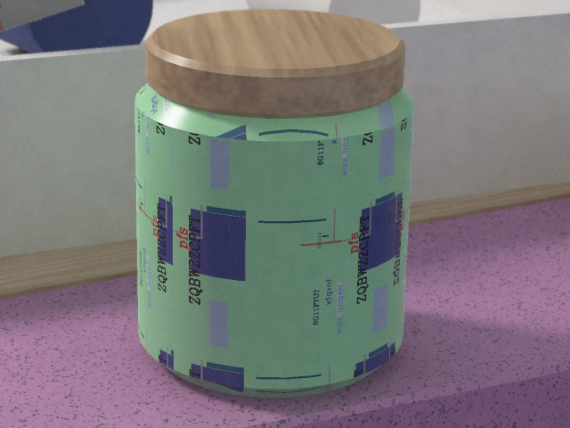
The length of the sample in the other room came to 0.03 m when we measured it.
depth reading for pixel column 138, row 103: 0.47 m
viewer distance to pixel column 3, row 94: 0.56 m
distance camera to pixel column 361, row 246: 0.46 m
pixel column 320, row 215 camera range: 0.45 m
